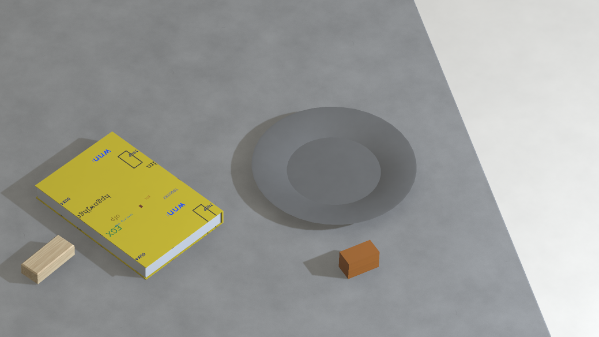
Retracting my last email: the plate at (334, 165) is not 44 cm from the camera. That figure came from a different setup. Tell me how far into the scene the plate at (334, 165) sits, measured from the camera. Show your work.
Physical size ≈ 20.6 cm
Opposite edges: (252, 165), (415, 165)
Size in the image = 415 − 252 = 163 px
Focal length ≈ 3110 px
Depth = focal length × physical size ÷ size in the image = 3110 × 20.6 ÷ 163 = 393.0 cm
